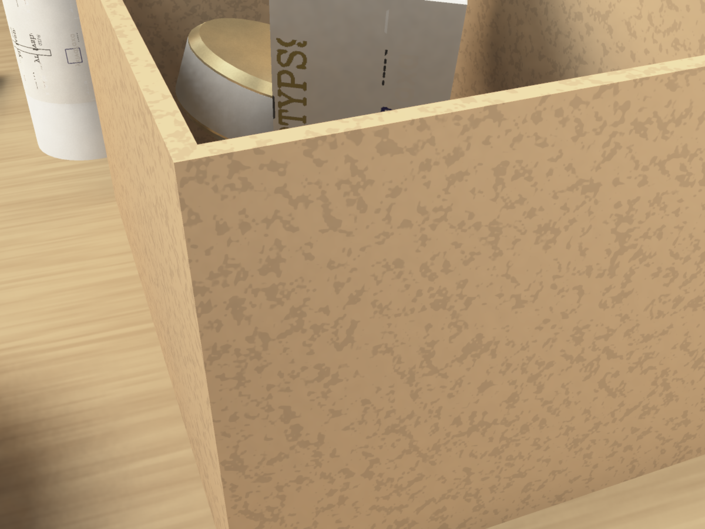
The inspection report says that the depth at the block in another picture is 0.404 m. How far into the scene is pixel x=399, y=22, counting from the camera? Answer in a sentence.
The depth is 0.296 m.

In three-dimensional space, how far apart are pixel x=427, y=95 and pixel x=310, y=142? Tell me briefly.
Approximately 0.129 m.

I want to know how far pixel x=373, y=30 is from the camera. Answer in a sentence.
Its depth is about 0.3 m.

